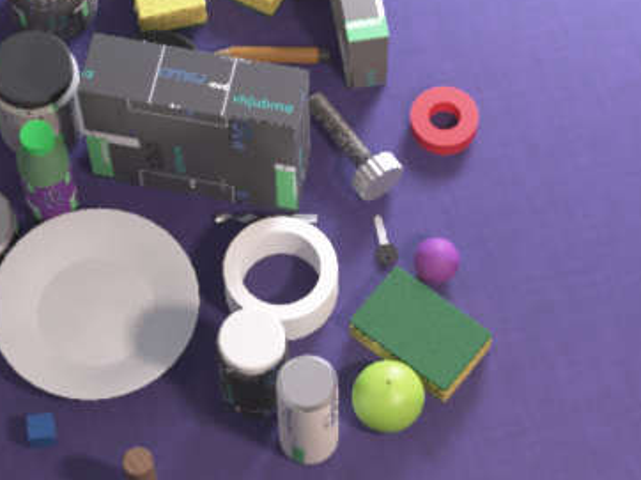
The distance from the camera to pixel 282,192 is 2.1m.
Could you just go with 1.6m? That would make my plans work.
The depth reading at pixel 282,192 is 2.1m.
